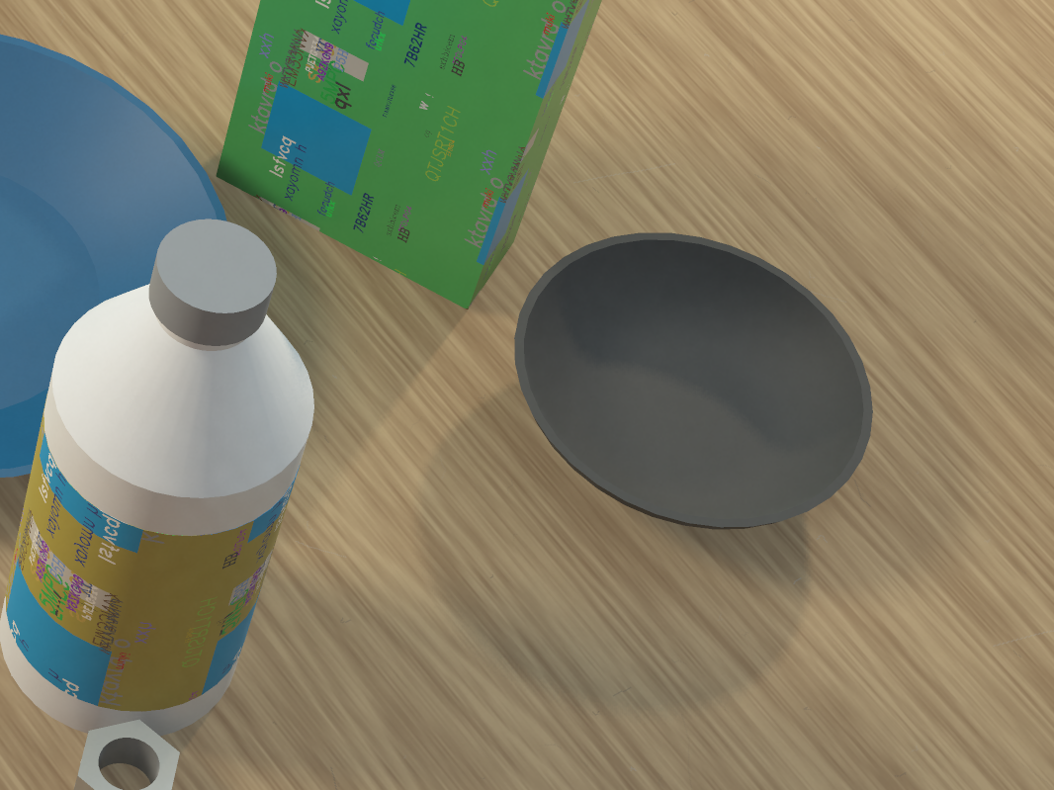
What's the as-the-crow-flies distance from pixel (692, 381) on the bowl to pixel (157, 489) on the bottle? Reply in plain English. Close to 261 millimetres.
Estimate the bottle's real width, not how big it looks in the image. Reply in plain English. Around 67 millimetres across.
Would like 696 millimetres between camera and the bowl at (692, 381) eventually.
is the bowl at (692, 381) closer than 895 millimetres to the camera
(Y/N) N
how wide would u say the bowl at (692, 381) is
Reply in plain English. Around 113 millimetres across.
